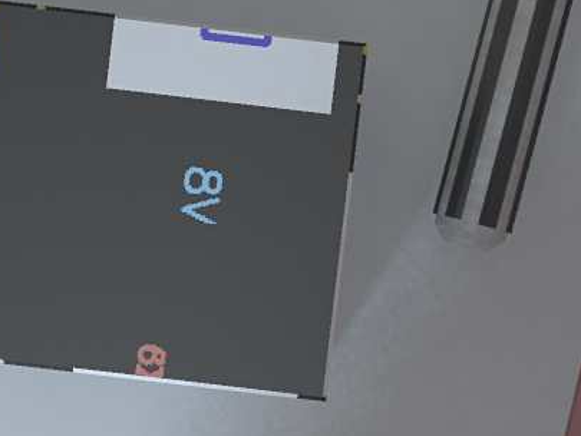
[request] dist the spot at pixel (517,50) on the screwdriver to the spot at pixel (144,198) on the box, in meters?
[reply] 0.134 m.
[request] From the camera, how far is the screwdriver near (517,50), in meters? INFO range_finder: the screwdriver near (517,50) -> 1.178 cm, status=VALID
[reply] I think there's been a mix-up: it looks like 1.178 m, not 1.178 cm.
